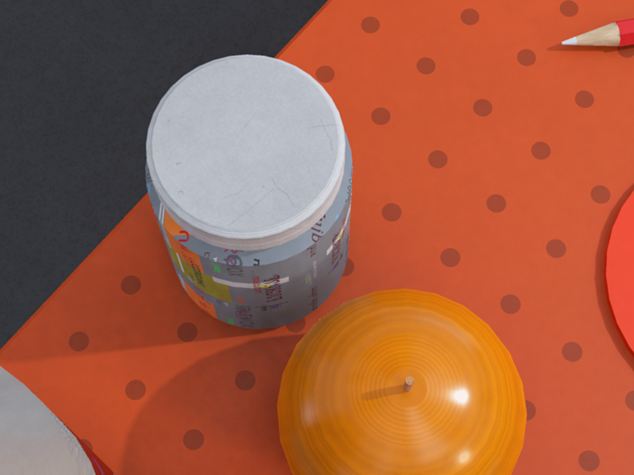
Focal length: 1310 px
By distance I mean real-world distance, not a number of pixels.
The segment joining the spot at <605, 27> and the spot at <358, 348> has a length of 180mm.
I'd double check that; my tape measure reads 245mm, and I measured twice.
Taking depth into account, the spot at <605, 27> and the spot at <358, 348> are 245mm apart.
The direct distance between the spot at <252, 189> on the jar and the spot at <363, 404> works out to 97mm.
